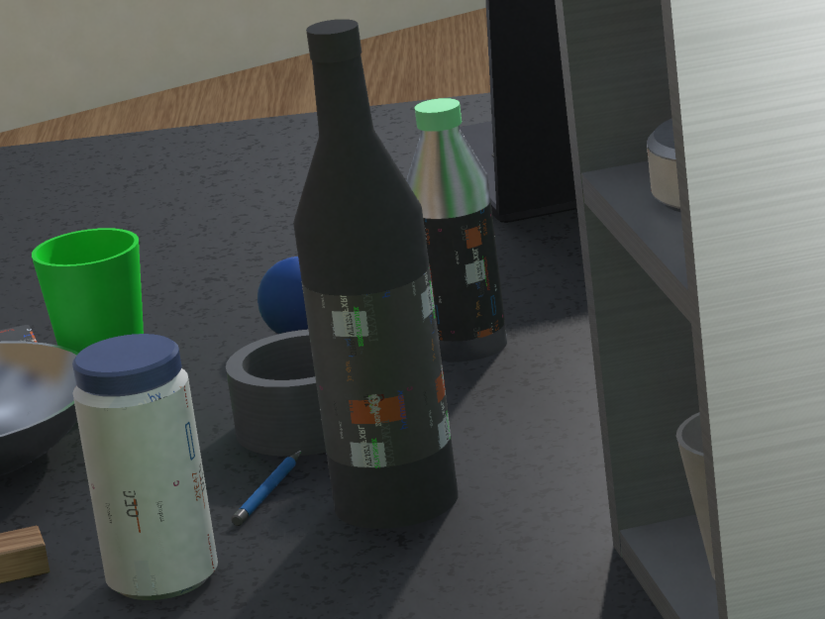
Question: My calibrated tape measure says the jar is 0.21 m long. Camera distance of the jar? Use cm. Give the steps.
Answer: Physical span = 21.0 cm (given)
Endpoints: (122, 335), (165, 597)
Apparent span = sqrt((165 - 122)^2 + (597 - 335)^2) = 266 px
Focal length: about 3100 px
Distance = focal length * physical span / apparent span = 3100 * 21.0 / 266 = 244.7 cm
